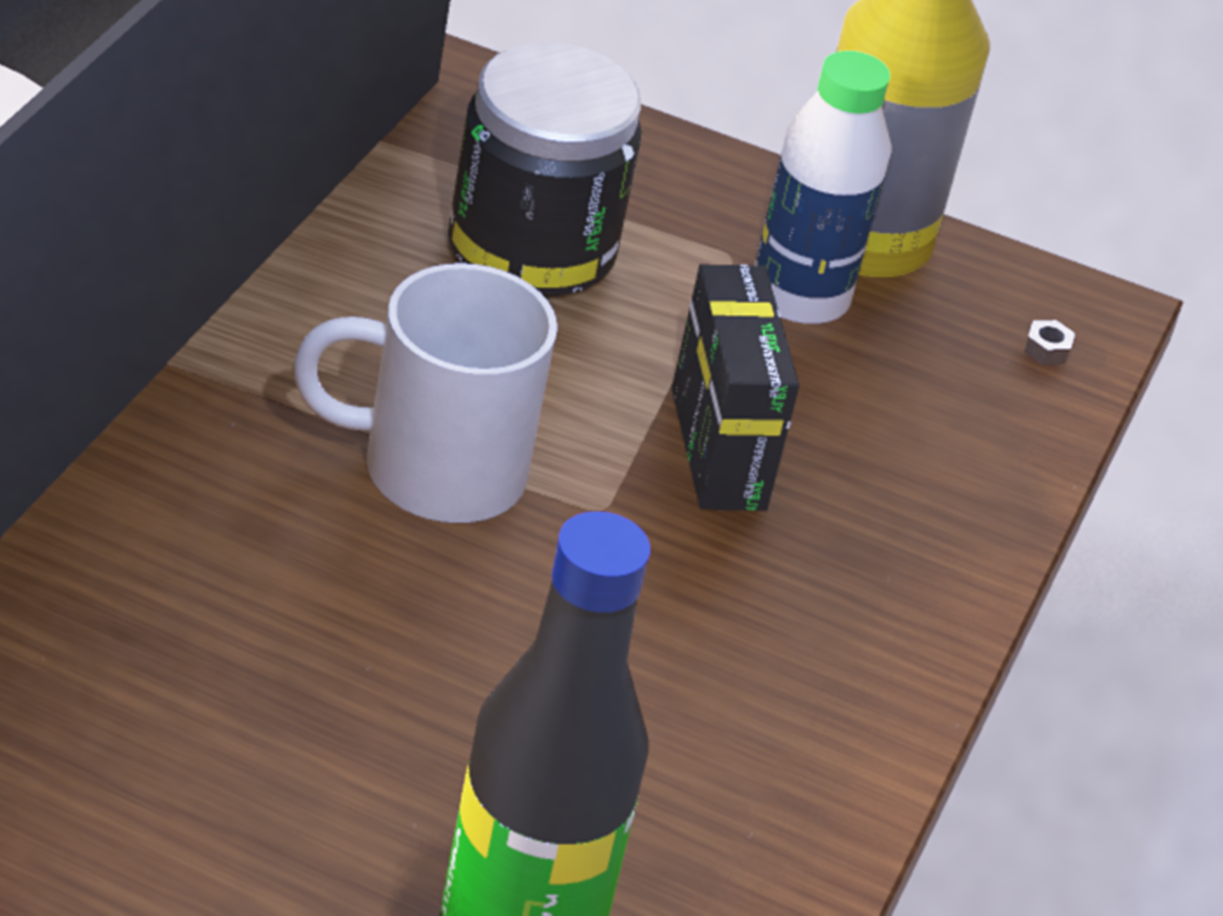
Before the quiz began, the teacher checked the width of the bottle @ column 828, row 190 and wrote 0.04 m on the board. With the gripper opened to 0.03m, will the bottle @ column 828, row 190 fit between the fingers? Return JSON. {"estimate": false}
